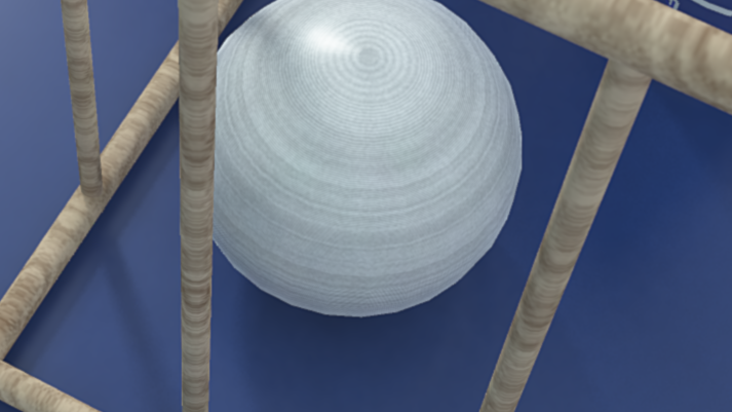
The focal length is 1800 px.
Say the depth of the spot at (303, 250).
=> Approx. 13.2 inches
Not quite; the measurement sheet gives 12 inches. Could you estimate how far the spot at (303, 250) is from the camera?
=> 12 inches
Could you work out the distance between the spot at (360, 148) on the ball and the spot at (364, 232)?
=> Approx. 0.6 inches
